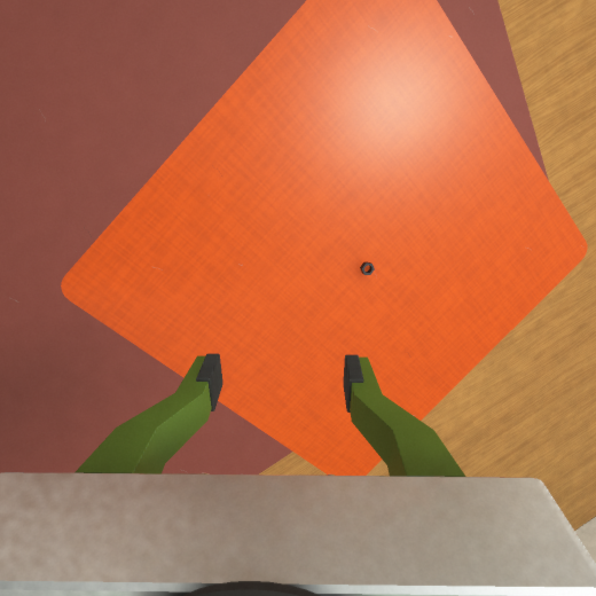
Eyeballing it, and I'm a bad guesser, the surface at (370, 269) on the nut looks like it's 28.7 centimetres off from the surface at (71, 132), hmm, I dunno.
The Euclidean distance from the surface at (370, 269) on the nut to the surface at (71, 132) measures 30.5 centimetres.
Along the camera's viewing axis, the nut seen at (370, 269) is 41.3 centimetres out.
